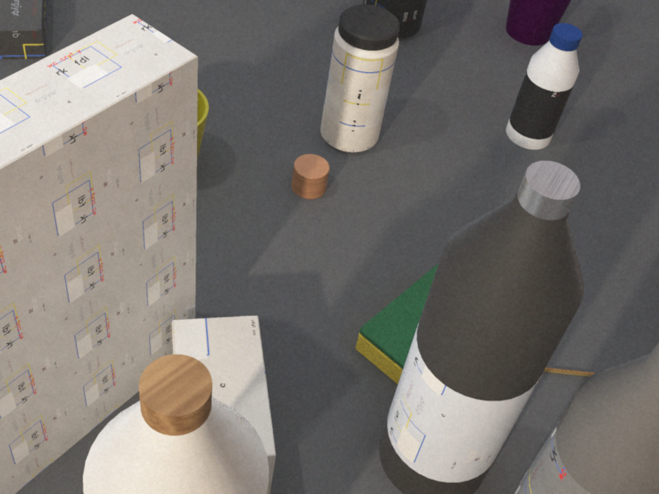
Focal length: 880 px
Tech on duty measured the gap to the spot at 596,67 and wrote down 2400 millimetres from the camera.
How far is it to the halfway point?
1200 millimetres
